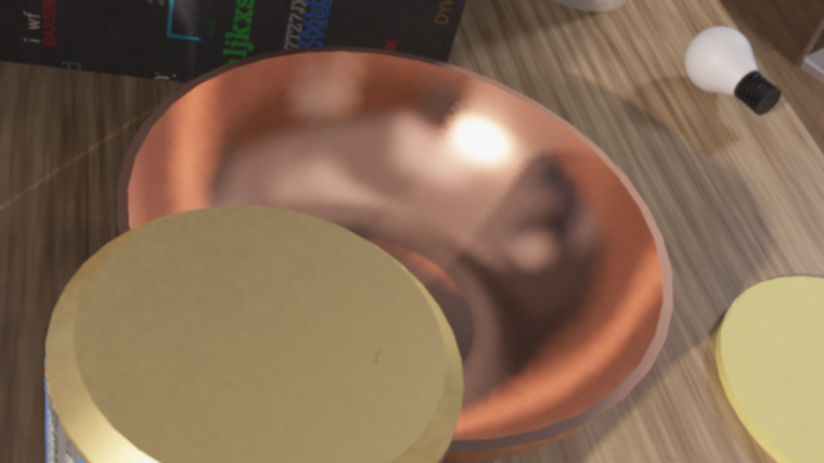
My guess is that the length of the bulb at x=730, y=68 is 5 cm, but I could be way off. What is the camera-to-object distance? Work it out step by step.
Physical size ~ 4.2 cm
Edge pixels: (690, 45), (781, 91)
Size in the image = sqrt((781 - 690)**2 + (91 - 45)**2) = 102 px
Focal length ~ 1090 px
Depth = focal length * physical size / size in the image = 1090 * 4.2 / 102 = 44.9 cm
